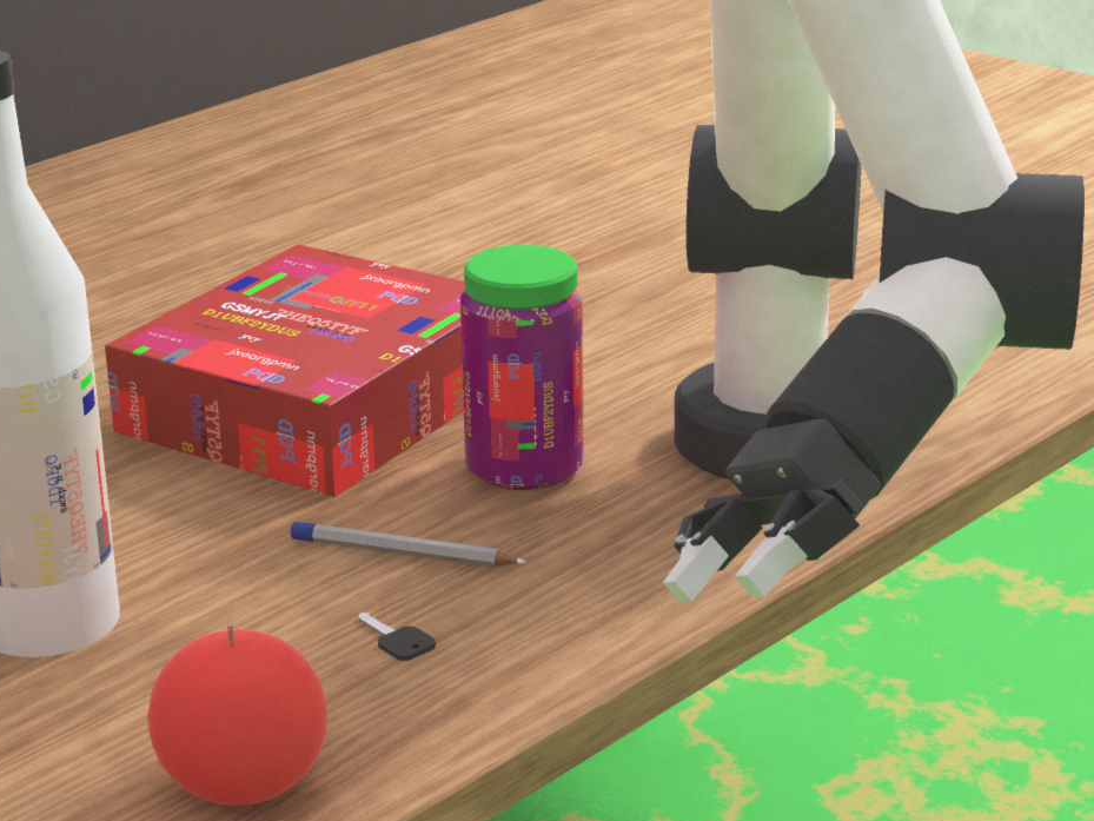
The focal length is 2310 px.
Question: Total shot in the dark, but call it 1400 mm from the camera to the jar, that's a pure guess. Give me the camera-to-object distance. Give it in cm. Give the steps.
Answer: True span ≈ 13.7 cm
Edges: (521, 245), (523, 489)
Apparent span = √((523 − 521)² + (489 − 245)²) = 244 px
Distance = focal length × true span / apparent span = 2310 × 13.7 / 244 = 129.7 cm
